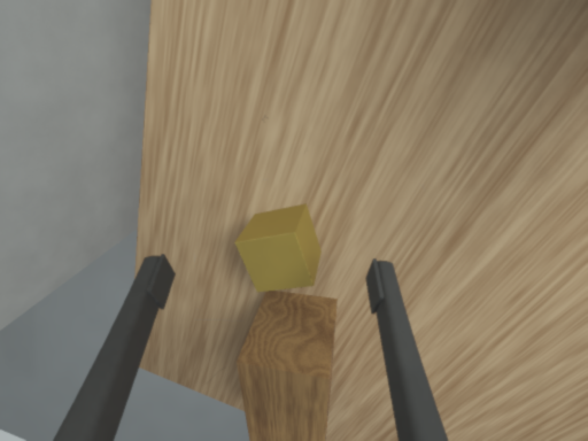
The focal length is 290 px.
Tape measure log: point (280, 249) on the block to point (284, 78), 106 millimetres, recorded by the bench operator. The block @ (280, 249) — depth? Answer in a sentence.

That's 188 millimetres.

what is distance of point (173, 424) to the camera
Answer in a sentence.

It's 2789 millimetres away.

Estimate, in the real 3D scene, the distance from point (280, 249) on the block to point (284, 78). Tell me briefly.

From what you told me, 106 millimetres.

